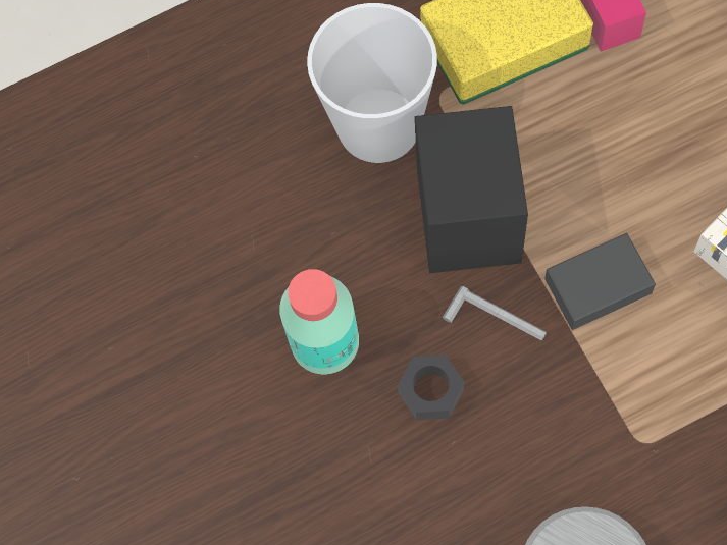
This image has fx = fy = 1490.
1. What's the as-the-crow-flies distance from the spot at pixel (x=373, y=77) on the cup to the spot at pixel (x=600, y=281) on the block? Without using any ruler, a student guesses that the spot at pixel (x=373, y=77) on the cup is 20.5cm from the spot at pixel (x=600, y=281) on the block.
Somewhere around 22.3cm.
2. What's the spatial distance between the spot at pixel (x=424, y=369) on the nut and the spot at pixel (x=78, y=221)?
Looks like 27.2cm.
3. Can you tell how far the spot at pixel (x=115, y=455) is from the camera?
The spot at pixel (x=115, y=455) sits about 100.6cm away.
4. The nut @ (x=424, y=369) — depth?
Looks like 99.9cm.
